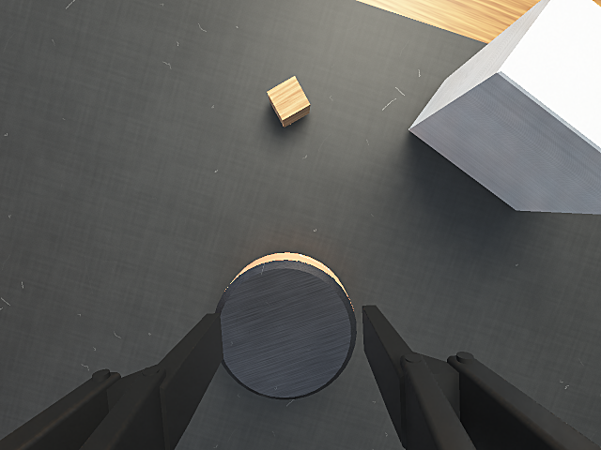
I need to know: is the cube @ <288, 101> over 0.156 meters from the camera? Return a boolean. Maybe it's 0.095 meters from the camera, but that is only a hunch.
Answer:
True.
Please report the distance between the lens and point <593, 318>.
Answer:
0.222 meters.
